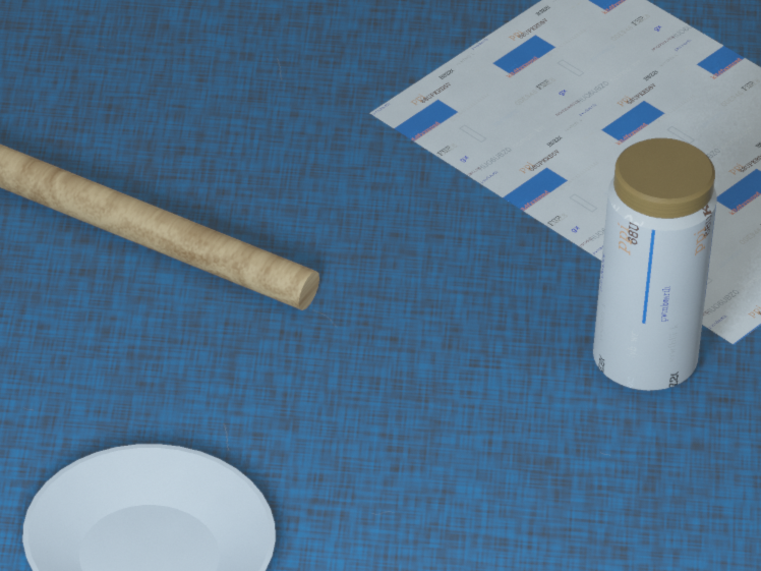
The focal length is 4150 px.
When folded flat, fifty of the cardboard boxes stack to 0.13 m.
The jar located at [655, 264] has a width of 0.06 m.
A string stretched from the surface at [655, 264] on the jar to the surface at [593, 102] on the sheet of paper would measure 0.29 m.
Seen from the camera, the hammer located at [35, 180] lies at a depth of 2.53 m.
